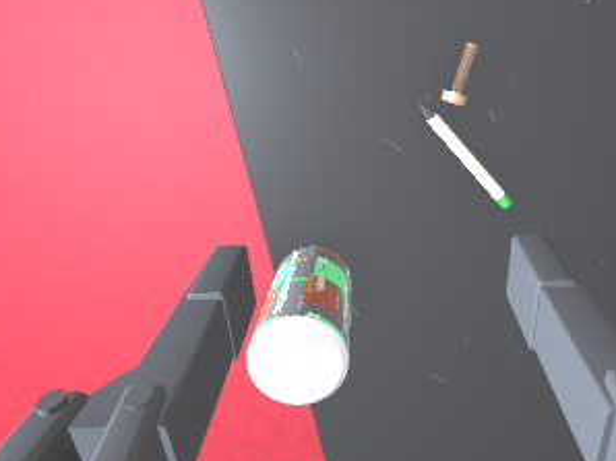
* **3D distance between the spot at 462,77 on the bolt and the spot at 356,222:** 148mm.
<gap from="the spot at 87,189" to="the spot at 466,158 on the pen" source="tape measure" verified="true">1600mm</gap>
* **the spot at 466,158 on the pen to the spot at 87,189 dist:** 1600mm.
